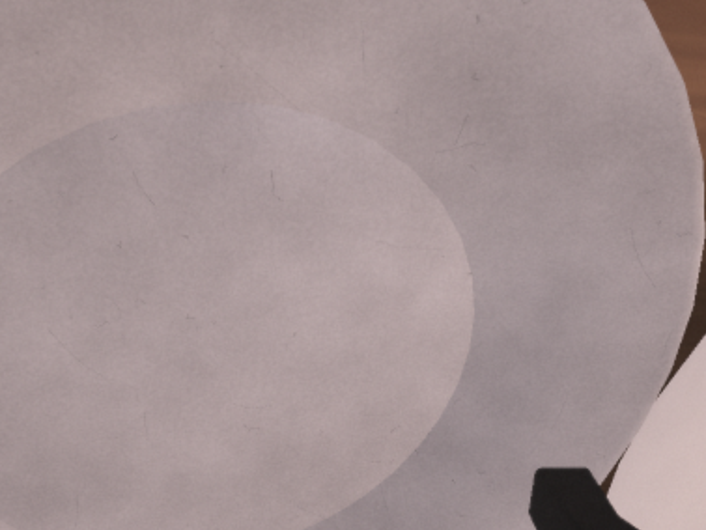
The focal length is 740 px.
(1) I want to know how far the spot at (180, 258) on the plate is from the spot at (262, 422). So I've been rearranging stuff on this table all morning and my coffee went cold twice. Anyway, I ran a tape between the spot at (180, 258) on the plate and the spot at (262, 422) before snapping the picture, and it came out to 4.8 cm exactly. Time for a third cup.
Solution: I get 4.8 cm.
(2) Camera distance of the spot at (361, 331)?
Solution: That's 16.2 cm.
